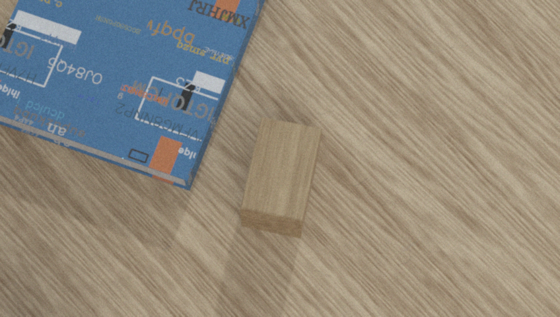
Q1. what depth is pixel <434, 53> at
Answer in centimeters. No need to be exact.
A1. 82 cm.

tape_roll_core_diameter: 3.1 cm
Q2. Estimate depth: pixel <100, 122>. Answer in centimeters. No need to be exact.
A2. 78 cm.

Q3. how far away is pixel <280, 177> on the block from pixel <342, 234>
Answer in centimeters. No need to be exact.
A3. 7 cm.

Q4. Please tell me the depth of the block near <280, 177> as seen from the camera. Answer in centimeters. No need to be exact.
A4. 75 cm.

